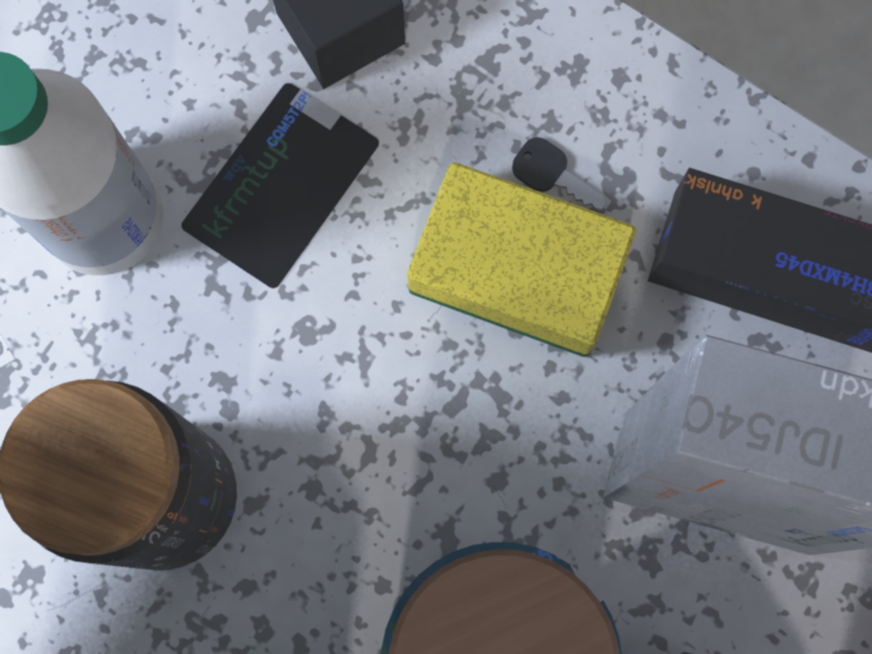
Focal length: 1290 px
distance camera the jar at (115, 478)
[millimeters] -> Approximately 433 millimetres.
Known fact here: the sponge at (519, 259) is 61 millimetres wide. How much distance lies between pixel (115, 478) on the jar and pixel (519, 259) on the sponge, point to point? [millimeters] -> Approximately 204 millimetres.
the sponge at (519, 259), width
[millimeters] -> 61 millimetres.
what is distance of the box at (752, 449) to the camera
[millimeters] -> Approximately 391 millimetres.
